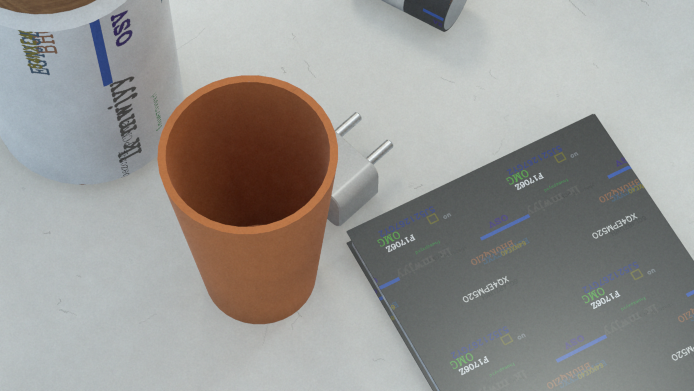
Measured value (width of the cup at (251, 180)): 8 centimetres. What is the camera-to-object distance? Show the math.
Physical size ≈ 8.0 cm (as stated)
Edge pixels: (181, 228), (337, 163)
Size in pixels = √((337 - 181)² + (228 - 163)²) = 169 px
Focal length ≈ 1960 px
Depth = focal length · physical size / size in pixels = 1960 · 8.0 / 169 = 92.8 cm
